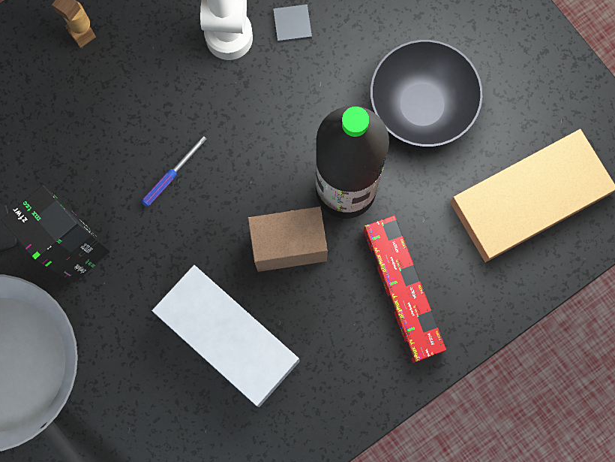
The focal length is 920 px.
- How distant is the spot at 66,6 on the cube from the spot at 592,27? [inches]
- Roughly 51.8 inches in a straight line.
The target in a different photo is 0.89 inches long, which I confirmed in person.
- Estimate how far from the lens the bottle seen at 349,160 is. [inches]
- Close to 42.7 inches.
